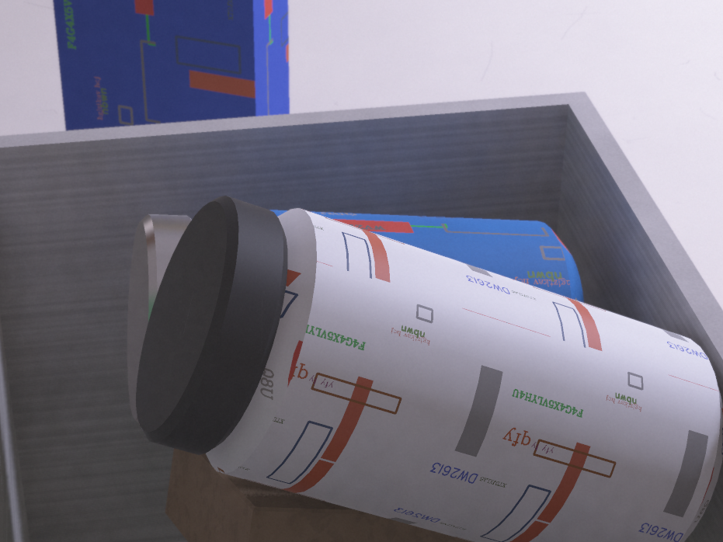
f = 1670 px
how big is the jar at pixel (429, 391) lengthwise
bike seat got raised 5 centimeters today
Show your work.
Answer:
Distance from the camera ≈ 40.4 cm
Endpoints: (154, 305), (712, 490)
Size in pixels = √((712 - 154)² + (490 - 305)²) = 588 px
True size = distance from the camera × size in pixels / focal length = 40.4 × 588 / 1670 = 14.2 cm
